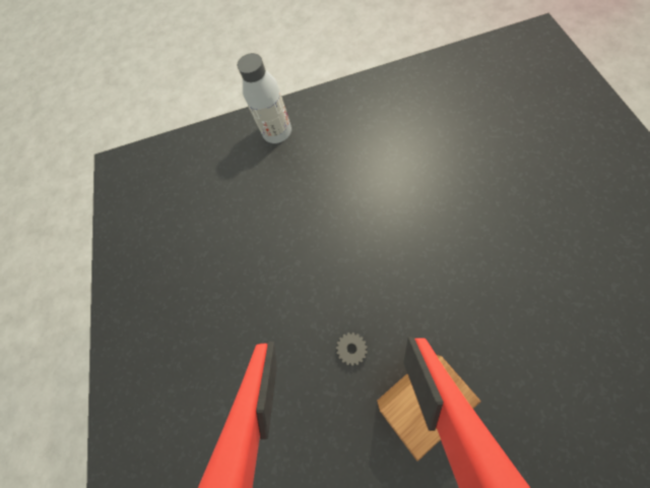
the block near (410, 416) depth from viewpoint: 9.6 inches
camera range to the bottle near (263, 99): 13.4 inches
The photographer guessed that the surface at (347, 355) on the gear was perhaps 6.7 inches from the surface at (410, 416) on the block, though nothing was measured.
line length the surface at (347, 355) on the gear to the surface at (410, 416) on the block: 3.2 inches
